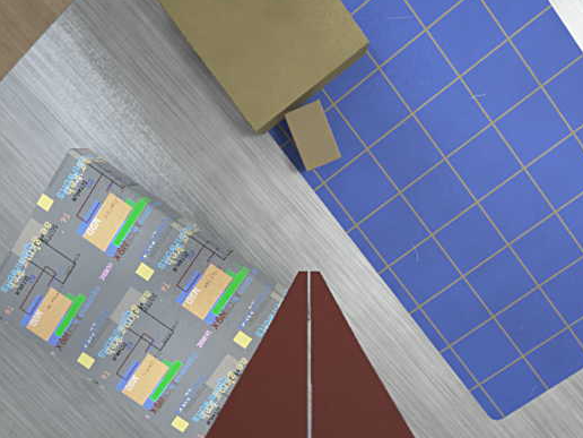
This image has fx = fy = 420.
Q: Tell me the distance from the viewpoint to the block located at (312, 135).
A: 318 mm
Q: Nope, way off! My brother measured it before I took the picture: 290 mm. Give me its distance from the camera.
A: 290 mm
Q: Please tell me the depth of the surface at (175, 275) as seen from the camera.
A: 320 mm
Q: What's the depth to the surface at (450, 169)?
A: 313 mm
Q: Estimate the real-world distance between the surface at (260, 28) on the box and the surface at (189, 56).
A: 70 mm
